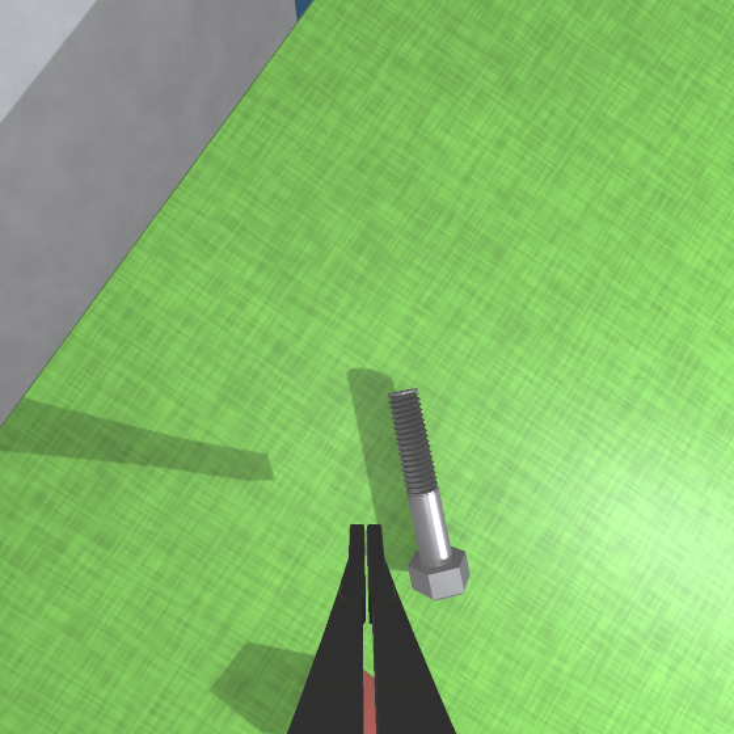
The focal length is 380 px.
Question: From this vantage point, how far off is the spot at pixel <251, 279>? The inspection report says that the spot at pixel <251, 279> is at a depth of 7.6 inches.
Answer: 7.6 inches.

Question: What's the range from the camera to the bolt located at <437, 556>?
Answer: 6.9 inches.

